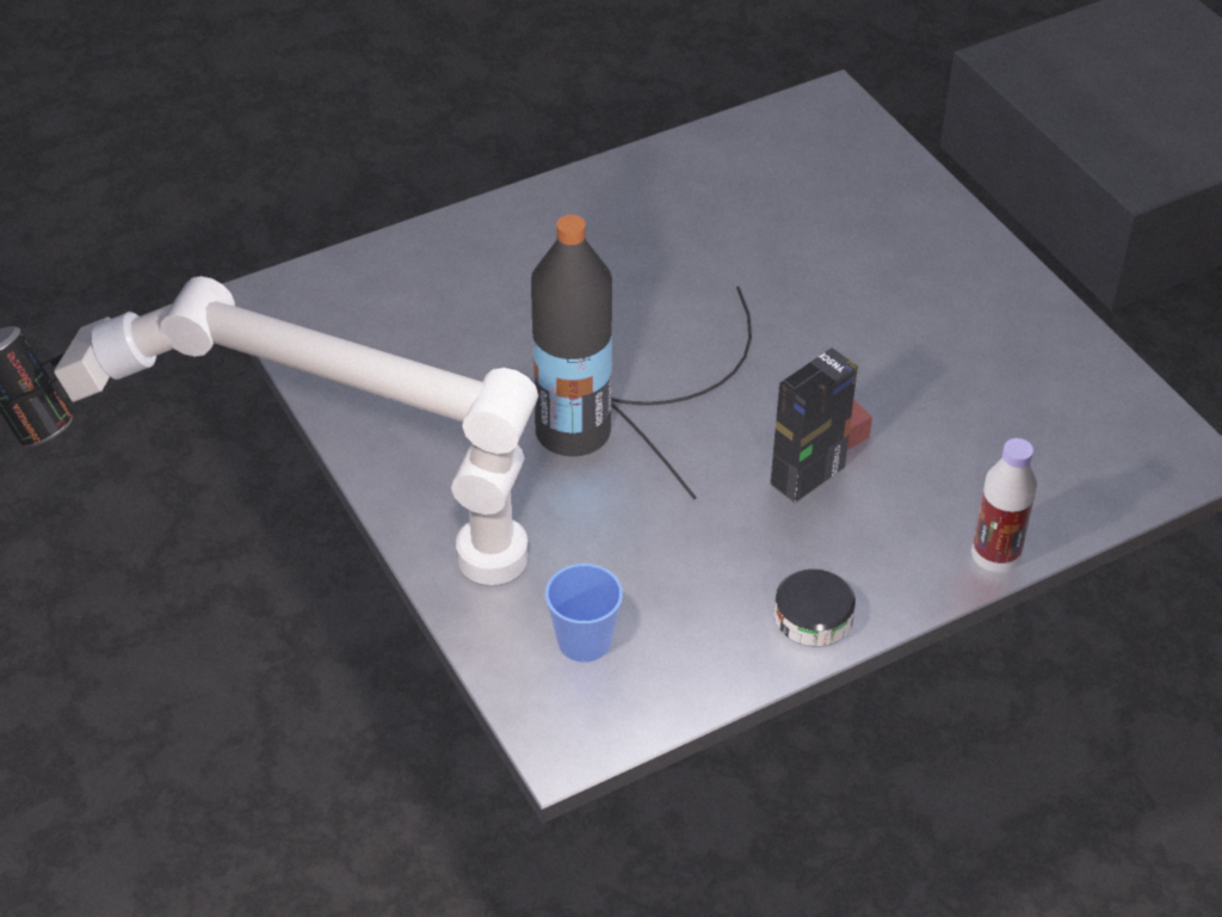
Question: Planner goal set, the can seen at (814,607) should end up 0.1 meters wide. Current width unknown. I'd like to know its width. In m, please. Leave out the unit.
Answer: 0.08

